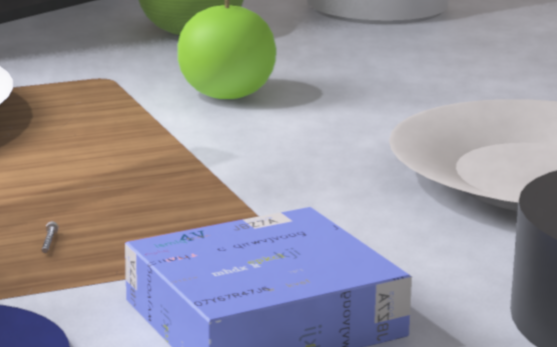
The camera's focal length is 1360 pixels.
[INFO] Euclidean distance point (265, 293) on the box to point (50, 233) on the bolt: 5.7 in
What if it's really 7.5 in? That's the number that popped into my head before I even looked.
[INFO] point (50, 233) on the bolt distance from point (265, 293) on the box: 5.7 in
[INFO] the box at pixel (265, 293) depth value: 20.4 in
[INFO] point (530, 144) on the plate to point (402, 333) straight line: 9.3 in
